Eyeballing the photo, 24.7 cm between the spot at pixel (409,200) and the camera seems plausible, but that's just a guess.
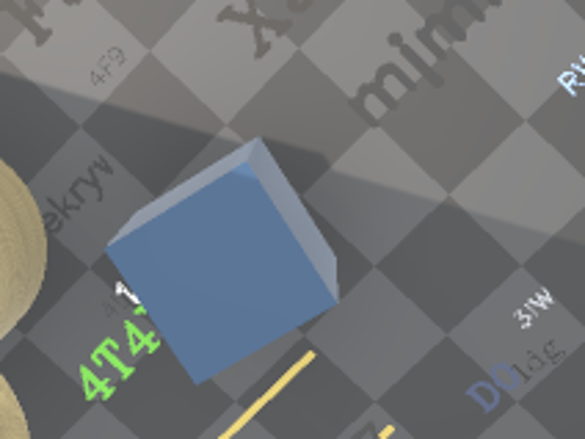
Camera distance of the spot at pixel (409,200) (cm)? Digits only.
28.9

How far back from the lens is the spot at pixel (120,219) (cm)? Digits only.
29.4

